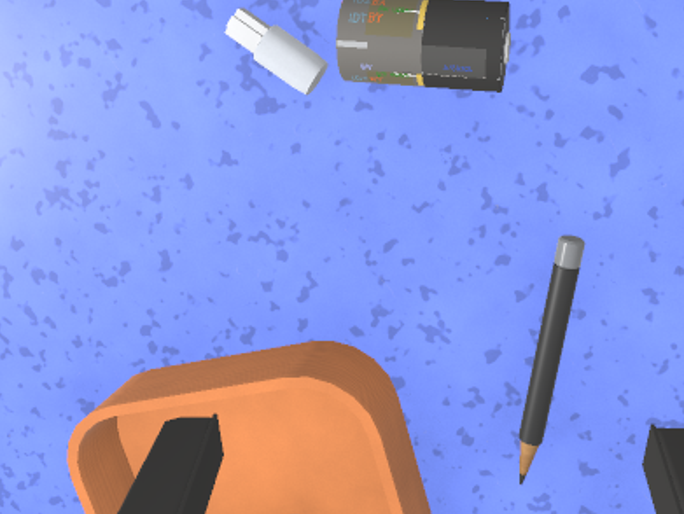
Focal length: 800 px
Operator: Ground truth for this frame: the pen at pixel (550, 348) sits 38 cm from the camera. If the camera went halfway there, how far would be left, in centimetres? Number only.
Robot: 19
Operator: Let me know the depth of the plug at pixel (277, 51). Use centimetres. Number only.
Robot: 36.8
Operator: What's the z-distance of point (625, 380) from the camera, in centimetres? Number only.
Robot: 38.8
